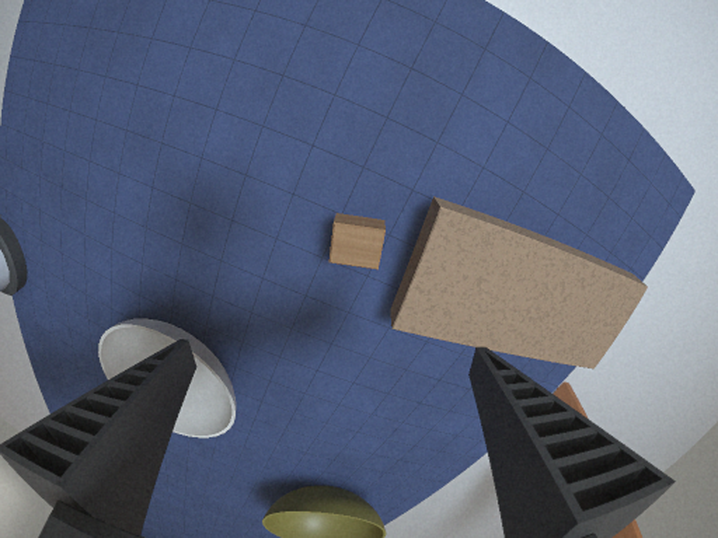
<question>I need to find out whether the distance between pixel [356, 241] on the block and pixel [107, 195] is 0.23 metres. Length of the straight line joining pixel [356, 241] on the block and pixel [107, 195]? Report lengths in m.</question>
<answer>0.196 metres.</answer>
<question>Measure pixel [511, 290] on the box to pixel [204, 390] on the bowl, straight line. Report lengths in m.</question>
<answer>0.281 metres.</answer>
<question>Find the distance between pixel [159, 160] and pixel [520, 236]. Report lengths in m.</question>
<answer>0.24 metres.</answer>
